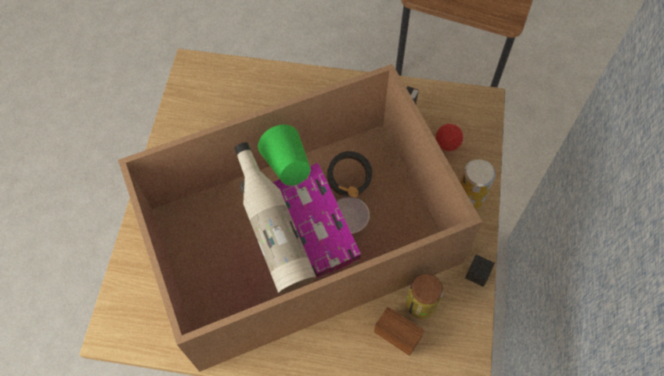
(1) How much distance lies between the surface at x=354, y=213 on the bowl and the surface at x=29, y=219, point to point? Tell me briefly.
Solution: ~1.54 meters
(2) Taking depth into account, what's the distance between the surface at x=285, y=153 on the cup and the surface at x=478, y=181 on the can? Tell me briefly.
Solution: 0.41 meters or so.
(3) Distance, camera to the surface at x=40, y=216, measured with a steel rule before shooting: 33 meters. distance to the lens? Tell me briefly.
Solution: 33 meters can't be right. It looks like about 2.54 meters.
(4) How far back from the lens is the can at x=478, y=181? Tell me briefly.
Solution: About 1.44 meters from the camera.
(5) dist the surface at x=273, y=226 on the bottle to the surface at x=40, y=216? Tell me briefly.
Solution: Close to 1.59 meters.
